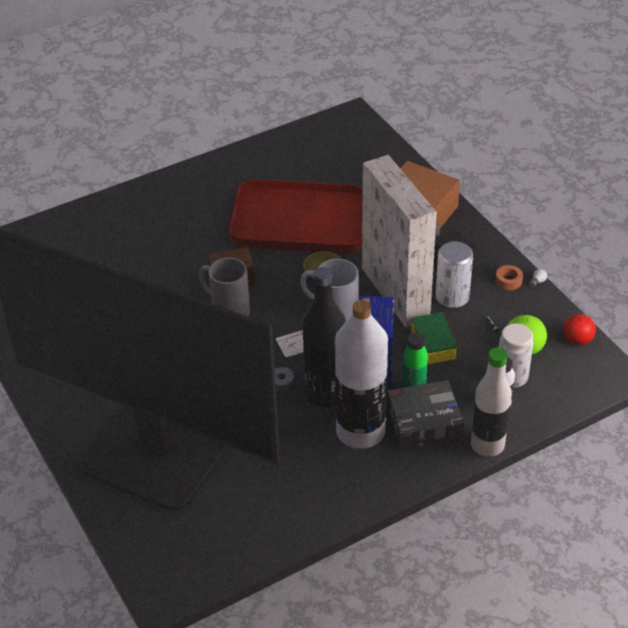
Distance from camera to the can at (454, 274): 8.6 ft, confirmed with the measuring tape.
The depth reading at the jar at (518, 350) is 8.1 ft.
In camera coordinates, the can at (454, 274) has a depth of 8.6 ft.
